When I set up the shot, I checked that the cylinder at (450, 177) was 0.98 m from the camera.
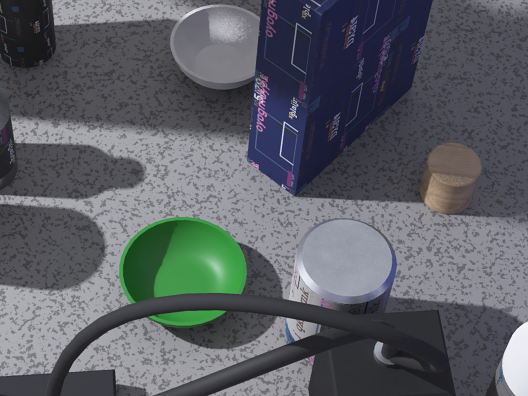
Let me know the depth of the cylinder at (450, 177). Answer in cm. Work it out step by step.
Depth = 98.0 cm (your figure)
So the depth is 98.0 cm.
